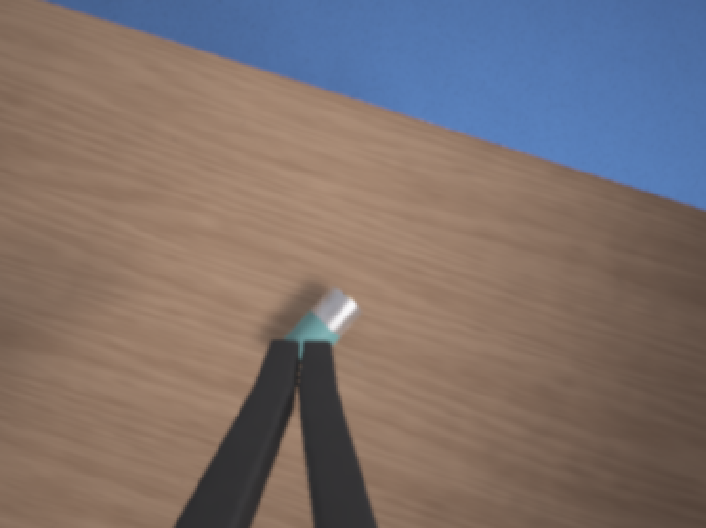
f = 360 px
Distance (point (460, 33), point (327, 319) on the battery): 115.3 cm
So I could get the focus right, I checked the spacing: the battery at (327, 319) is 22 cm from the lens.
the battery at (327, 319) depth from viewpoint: 22 cm
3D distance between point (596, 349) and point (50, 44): 44.6 cm
